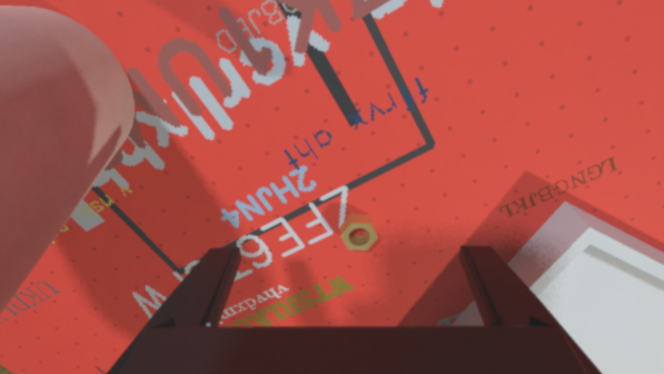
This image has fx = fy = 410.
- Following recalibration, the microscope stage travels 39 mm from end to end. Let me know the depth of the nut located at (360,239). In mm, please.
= 166
